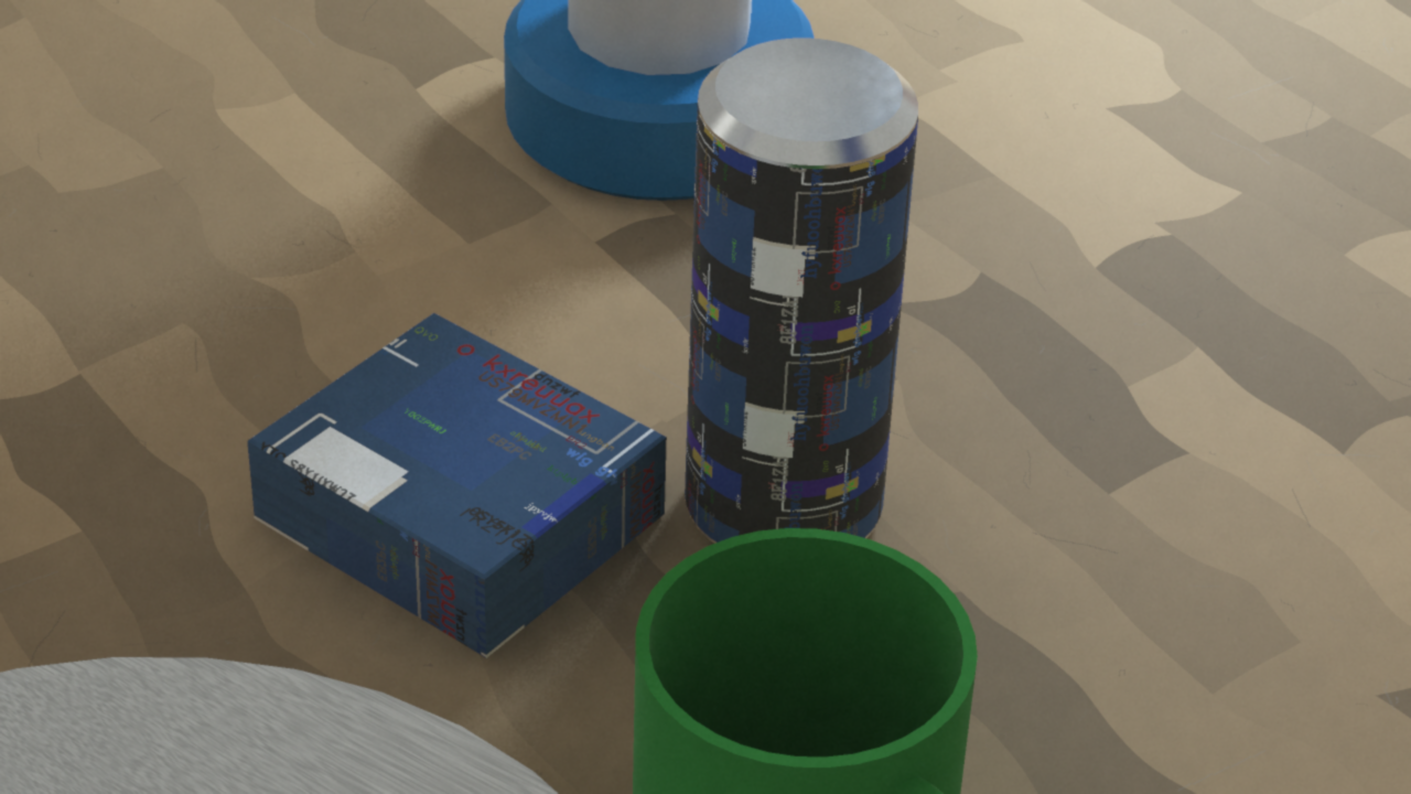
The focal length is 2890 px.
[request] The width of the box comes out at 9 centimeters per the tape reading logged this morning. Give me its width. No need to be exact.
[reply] 9 centimeters.
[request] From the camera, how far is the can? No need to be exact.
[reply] ~71 centimeters.
